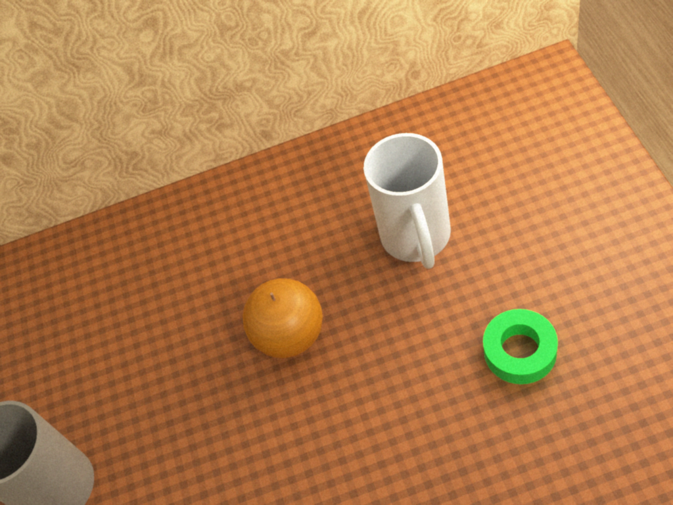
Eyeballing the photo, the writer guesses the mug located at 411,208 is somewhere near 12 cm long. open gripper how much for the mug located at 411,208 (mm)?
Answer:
about 64 millimetres
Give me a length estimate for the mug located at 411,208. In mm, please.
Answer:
about 119 millimetres
